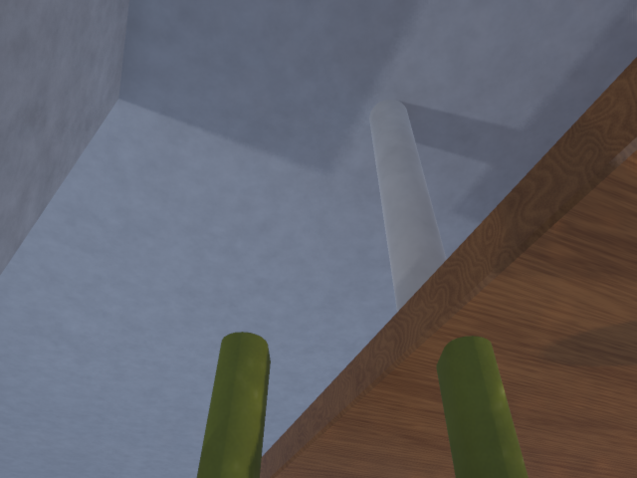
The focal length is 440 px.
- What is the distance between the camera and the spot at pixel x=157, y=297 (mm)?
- 1552 mm.
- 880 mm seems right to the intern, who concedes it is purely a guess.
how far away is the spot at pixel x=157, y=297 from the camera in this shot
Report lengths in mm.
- 1552 mm.
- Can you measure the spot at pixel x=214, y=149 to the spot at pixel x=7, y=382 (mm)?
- 1712 mm.
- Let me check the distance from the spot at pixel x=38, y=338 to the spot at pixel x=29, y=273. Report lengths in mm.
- 423 mm.
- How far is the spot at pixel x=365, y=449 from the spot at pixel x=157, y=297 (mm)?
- 1372 mm.
